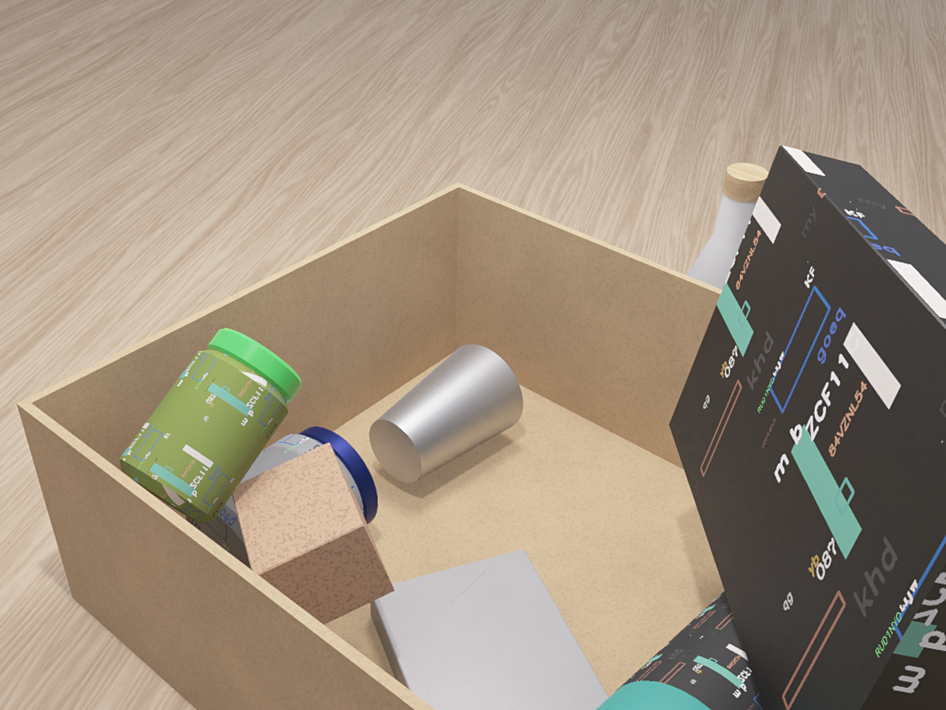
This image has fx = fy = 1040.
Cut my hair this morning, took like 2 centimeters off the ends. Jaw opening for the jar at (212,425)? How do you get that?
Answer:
Distance from the camera ≈ 60.0 cm
Edge pixels: (168, 393), (258, 455)
Size in the image = √((258 - 168)² + (455 - 393)²) = 109 px
Actual size = distance from the camera · size in the image / focal length = 60.0 · 109 / 1040 = 6.3 cm
